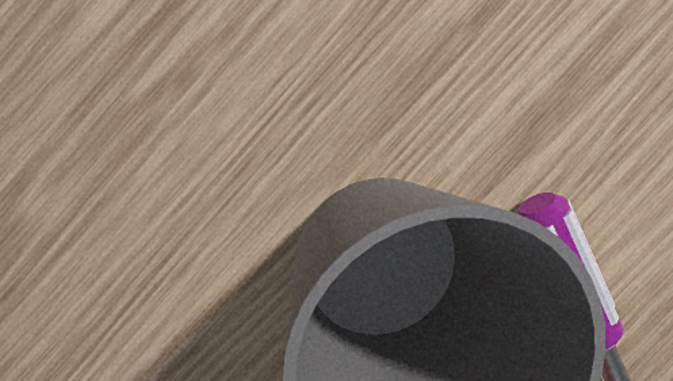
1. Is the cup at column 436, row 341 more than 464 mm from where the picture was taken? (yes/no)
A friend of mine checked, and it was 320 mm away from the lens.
No.
